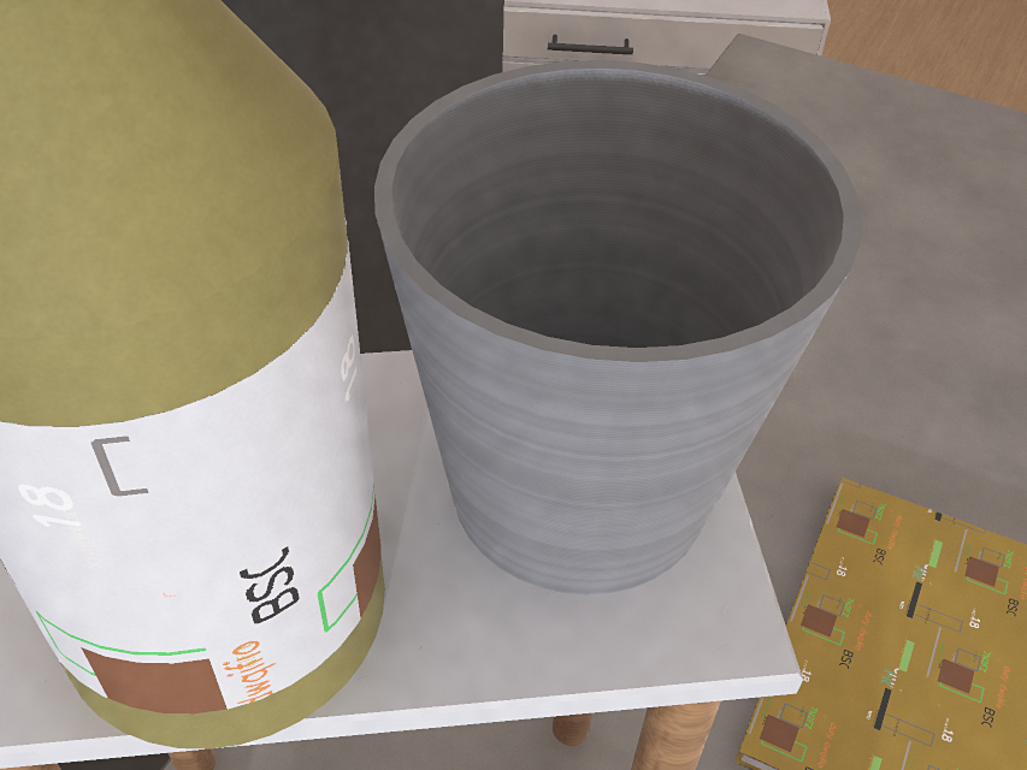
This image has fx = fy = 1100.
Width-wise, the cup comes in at 3.1 inches.
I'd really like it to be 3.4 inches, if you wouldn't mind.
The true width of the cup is 3.1 inches.
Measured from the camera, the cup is 9.5 inches away.
